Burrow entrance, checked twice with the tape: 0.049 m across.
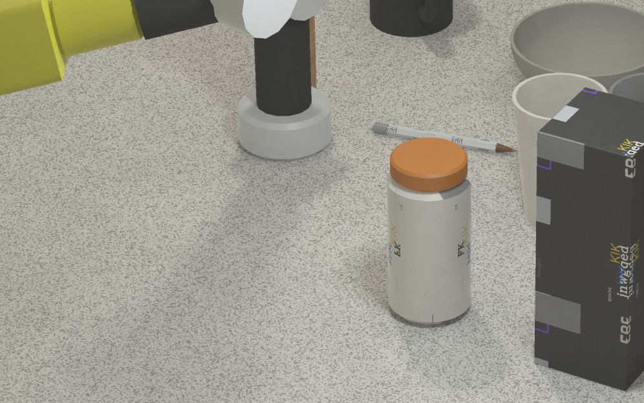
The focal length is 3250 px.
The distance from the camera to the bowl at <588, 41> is 2.8 m.
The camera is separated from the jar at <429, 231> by 2.4 m.
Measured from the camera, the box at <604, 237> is 2.3 m away.
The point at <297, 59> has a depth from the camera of 2.6 m.
